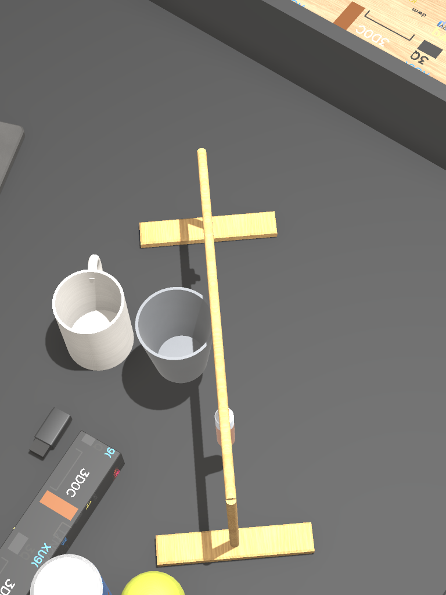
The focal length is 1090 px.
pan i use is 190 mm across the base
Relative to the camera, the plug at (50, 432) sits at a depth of 1163 mm.
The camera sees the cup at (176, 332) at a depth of 1170 mm.
